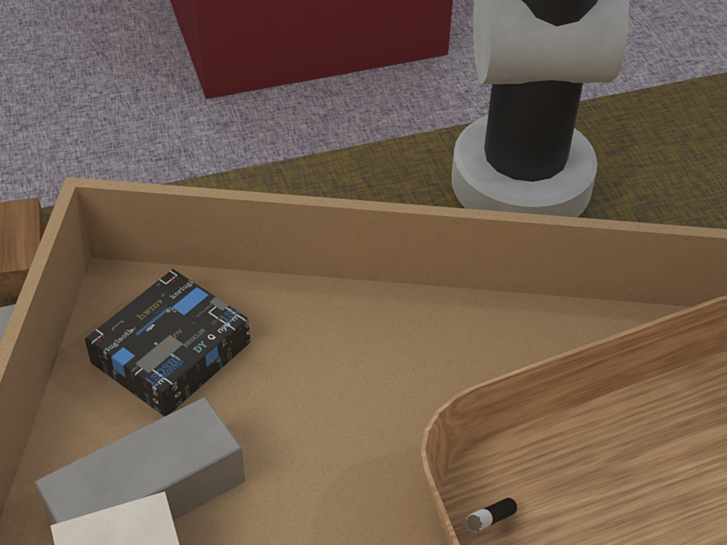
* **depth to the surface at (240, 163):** 1.93 m.
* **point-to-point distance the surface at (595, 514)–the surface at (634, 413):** 0.08 m.
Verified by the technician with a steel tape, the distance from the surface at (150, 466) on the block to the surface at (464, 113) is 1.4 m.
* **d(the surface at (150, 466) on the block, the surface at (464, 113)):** 1.4 m.
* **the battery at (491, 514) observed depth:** 0.65 m.
